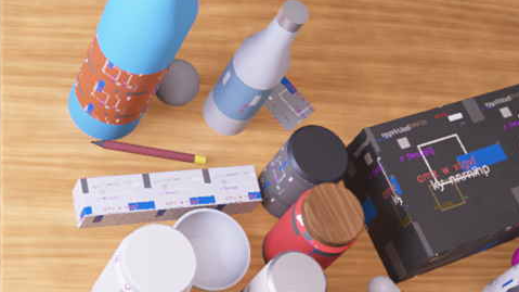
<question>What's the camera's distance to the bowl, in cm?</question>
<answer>119.9 centimetres</answer>
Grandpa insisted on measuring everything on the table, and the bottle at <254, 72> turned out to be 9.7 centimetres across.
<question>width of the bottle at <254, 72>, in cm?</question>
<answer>9.7 centimetres</answer>
